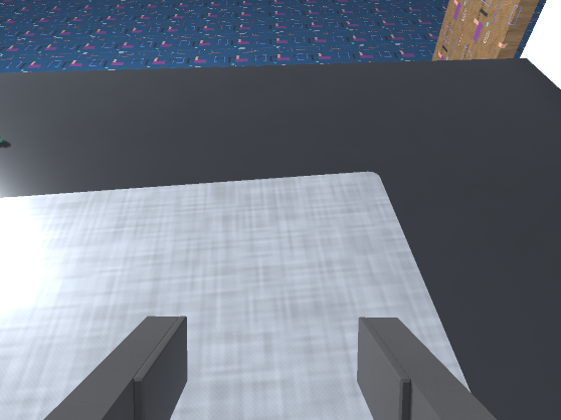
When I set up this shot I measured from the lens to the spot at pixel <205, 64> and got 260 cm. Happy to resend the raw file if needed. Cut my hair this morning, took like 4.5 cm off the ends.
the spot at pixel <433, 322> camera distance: 29.5 cm
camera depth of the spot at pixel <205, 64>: 260 cm
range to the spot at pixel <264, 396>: 25.6 cm
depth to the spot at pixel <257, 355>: 27.7 cm
